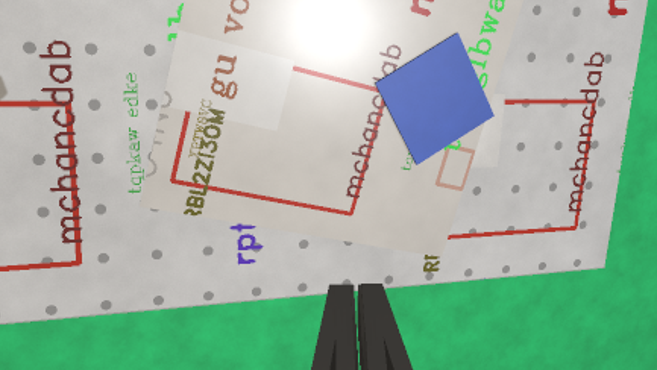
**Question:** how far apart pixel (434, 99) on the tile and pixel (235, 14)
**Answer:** About 5.9 inches

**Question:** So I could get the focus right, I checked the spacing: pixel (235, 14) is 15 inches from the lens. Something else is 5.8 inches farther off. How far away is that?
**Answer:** 20.8 inches

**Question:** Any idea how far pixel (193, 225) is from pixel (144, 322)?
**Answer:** About 32 inches

